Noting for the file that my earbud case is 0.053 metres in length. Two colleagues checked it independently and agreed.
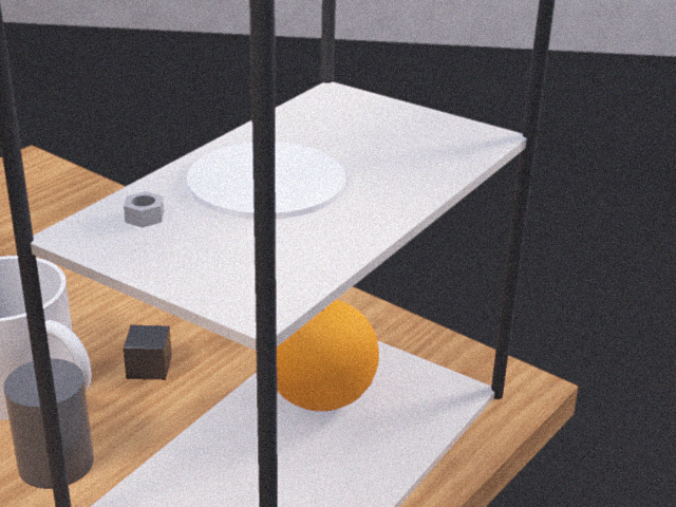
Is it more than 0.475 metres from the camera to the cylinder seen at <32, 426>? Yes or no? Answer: yes
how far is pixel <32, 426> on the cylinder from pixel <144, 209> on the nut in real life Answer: approx. 0.186 metres
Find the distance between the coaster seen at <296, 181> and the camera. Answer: approx. 0.593 metres
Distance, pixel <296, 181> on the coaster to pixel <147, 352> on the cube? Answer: approx. 0.231 metres
